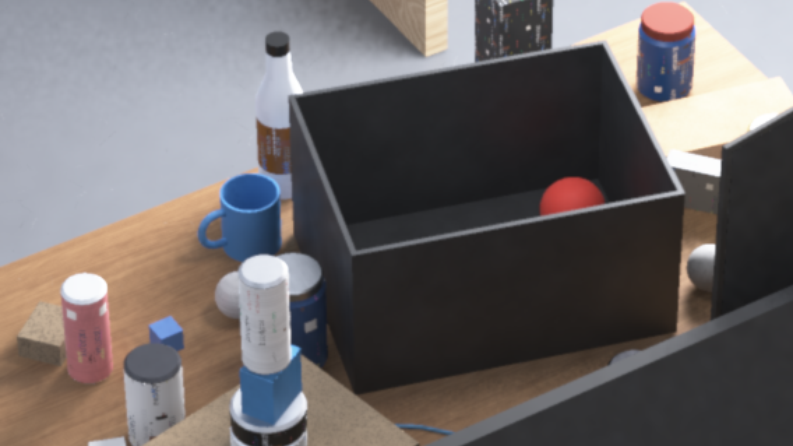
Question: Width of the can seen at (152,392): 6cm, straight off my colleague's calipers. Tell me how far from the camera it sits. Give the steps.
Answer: True size = 6.0 cm, as given
Endpoints: (125, 397), (182, 392)
Size in the image = √((182 - 125)² + (397 - 392)²) = 57 px
Focal length ≈ 3560 px
Distance = focal length × true size / size in the image = 3560 × 6.0 / 57 = 374.7 cm
